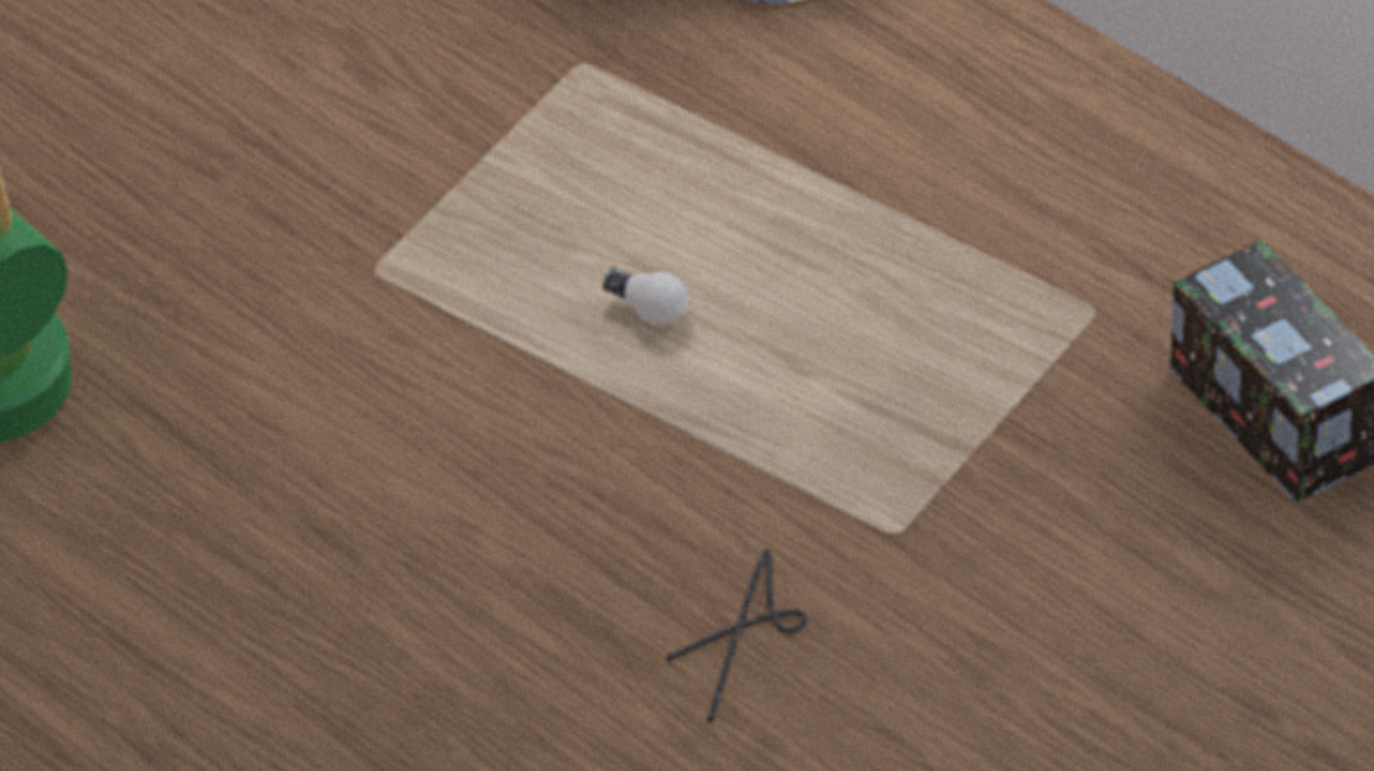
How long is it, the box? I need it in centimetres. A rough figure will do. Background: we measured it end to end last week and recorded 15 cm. 15 cm
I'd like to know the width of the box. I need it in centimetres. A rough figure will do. 10 cm
